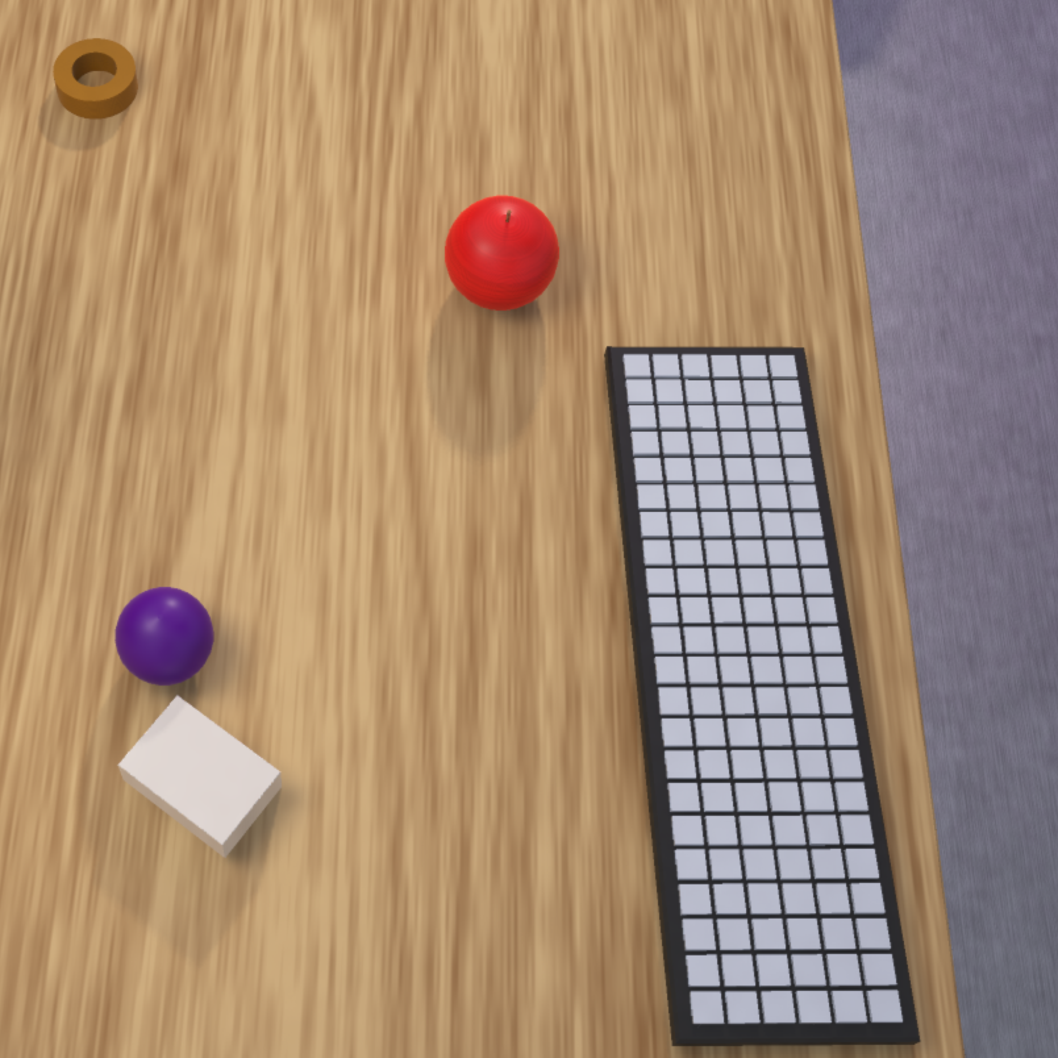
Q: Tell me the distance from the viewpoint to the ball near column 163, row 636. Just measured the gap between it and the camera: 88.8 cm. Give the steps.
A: Distance from the camera ≈ 88.8 cm (as stated)
No estimate is needed, so the answer is 88.8 cm.
